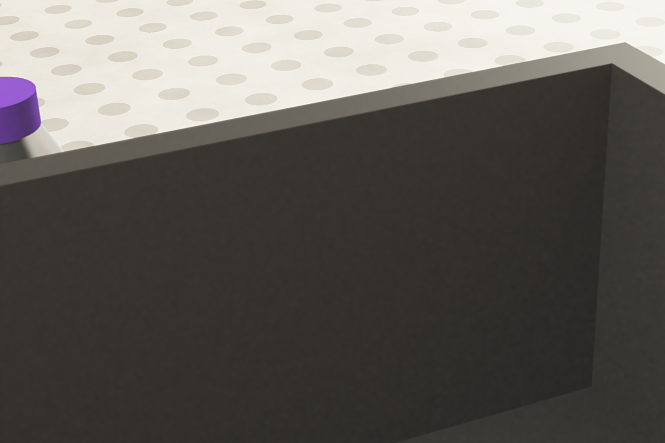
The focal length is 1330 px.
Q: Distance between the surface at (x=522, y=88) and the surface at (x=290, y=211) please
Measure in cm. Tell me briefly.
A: 7.7 centimetres or so.
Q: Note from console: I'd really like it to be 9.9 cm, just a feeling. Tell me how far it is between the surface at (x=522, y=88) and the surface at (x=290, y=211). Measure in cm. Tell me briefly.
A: Just about 7.7 centimetres.
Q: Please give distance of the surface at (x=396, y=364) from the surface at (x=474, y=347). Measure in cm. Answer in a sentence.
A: It's about 2.7 centimetres.
